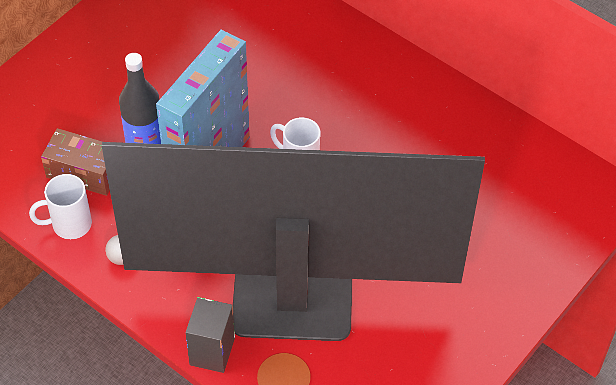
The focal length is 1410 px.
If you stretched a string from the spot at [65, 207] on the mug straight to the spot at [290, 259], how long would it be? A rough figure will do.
Looks like 0.5 m.

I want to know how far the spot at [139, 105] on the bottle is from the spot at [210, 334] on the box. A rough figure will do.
My estimate is 0.5 m.

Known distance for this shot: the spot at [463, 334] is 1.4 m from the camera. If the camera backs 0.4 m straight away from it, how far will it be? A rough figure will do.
That comes to 1.8 m.

